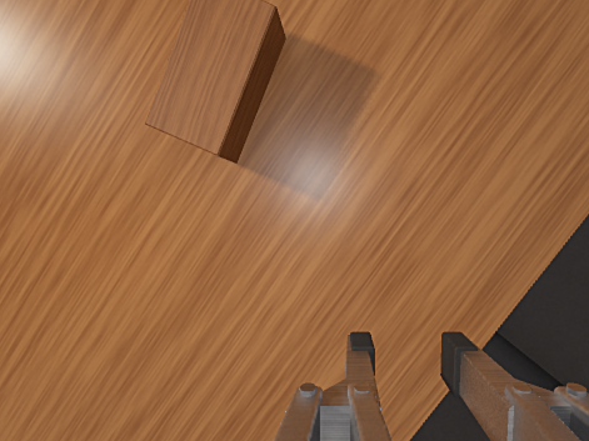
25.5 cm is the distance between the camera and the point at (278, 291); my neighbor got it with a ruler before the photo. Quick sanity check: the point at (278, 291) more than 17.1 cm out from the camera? yes
